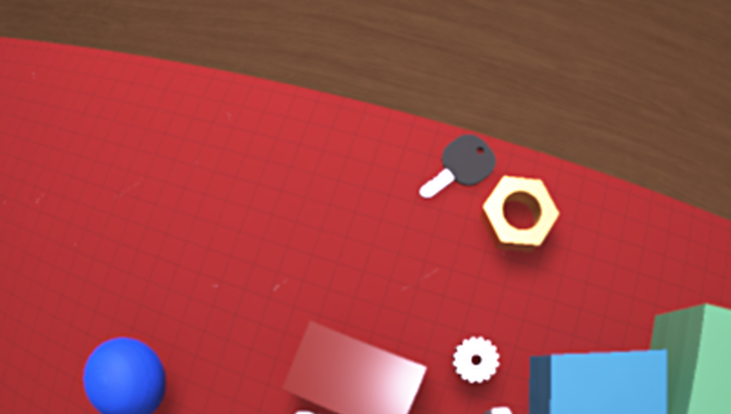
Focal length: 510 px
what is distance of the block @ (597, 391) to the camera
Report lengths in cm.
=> 19 cm
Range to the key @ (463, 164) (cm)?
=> 26 cm
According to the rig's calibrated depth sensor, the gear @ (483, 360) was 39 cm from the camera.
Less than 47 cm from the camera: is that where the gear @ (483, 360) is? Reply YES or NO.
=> YES
